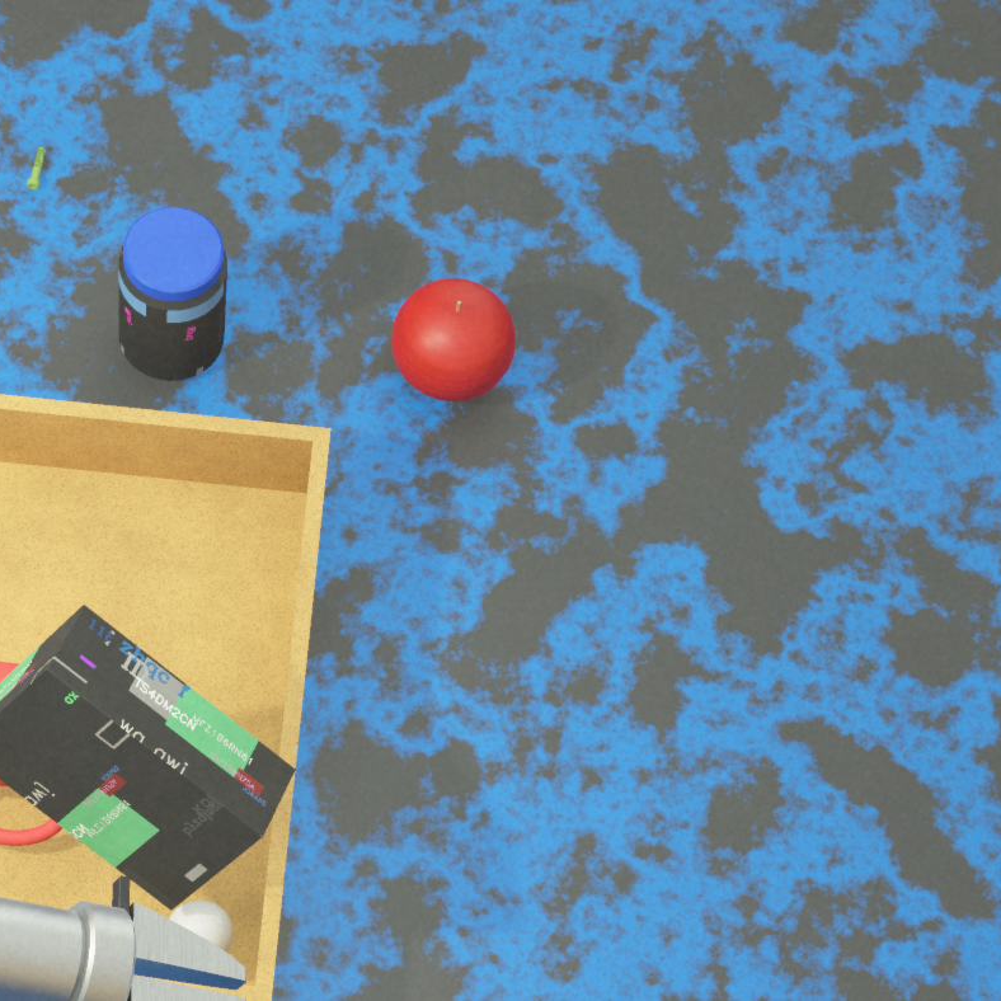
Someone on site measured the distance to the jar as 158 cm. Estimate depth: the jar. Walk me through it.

Distance = 158.0 cm (as stated)
So the depth is 158.0 cm.
